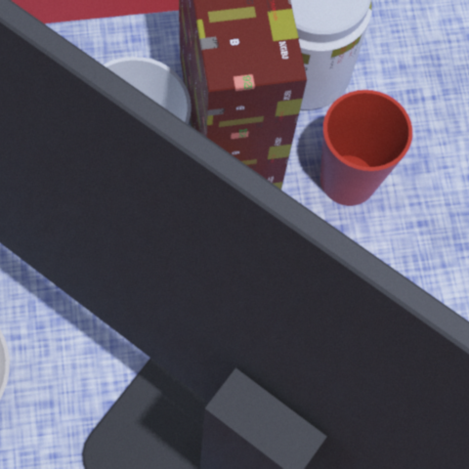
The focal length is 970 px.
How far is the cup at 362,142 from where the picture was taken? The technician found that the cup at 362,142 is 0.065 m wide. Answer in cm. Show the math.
Actual size ≈ 6.5 cm (your figure)
Edge pixels: (324, 117), (390, 171)
Size in the image = sqrt((390 - 324)^2 + (171 - 117)^2) = 85 px
Distance from the camera = focal length * actual size / size in the image = 970 * 6.5 / 85 = 74.2 cm
